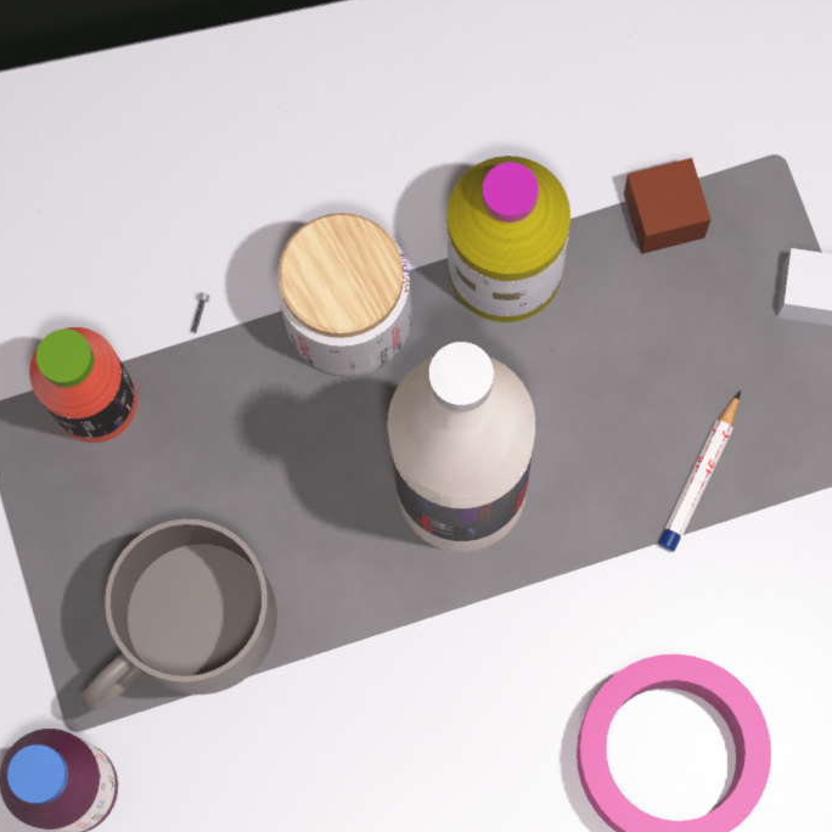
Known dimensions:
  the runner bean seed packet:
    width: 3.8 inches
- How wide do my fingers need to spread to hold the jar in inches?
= 2.9
